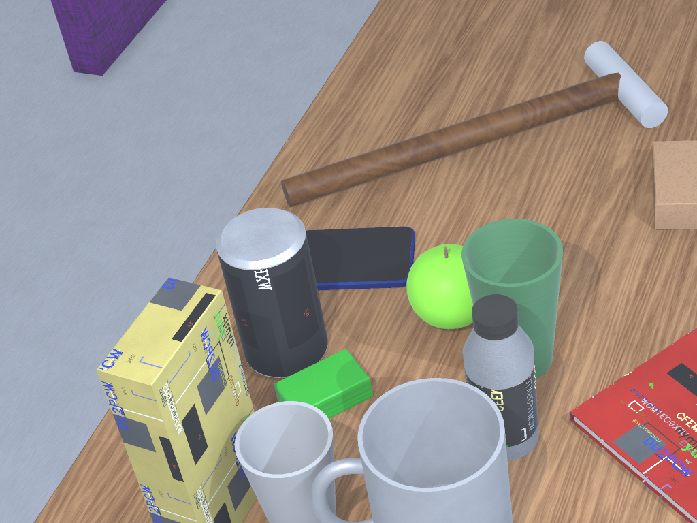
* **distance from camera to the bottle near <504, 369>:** 36 inches.
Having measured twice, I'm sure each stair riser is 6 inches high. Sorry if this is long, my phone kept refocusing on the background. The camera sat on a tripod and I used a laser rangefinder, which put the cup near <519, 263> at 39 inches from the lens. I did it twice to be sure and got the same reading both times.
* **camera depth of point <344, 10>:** 106 inches.
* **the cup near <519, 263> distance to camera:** 39 inches.
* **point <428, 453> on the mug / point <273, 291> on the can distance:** 6 inches.
